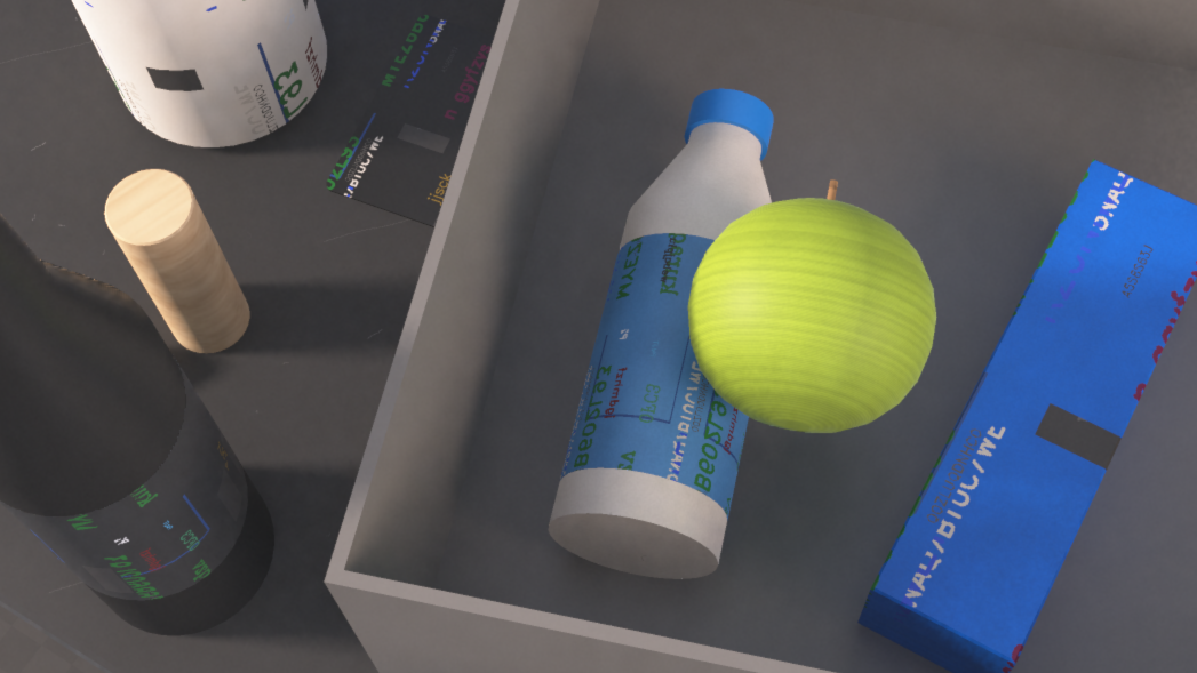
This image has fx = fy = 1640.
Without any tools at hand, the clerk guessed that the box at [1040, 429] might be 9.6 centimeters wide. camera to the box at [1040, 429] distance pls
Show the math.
True span ≈ 4.8 cm
Endpoints: (975, 386), (1112, 457)
Span in pixels = √((1112 − 975)² + (457 − 386)²) = 154 px
Distance from the camera = focal length × true span ÷ span in pixels = 1640 × 4.8 ÷ 154 = 51.1 cm
